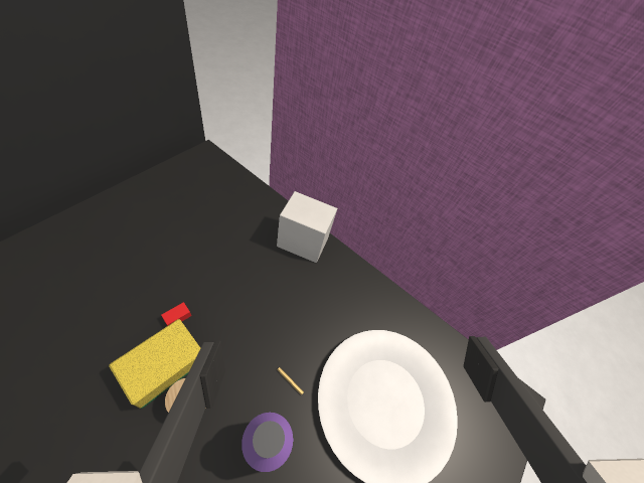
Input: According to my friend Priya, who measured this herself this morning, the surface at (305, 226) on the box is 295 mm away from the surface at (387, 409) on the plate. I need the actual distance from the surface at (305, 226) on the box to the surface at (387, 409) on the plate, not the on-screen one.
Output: Measured in 3D, the distance from the surface at (305, 226) on the box to the surface at (387, 409) on the plate is 295 mm.
